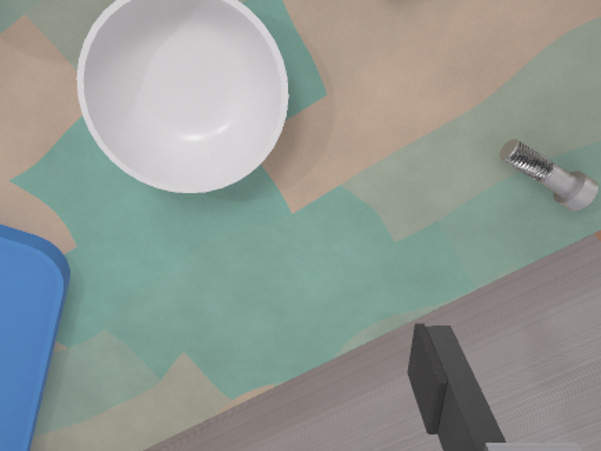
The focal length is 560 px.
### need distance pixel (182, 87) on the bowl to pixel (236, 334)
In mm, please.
Just about 159 mm.

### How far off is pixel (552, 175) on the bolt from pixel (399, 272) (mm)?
Somewhere around 95 mm.

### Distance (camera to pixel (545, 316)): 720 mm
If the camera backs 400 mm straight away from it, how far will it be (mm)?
That comes to 1120 mm.

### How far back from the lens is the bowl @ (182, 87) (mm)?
273 mm from the camera.

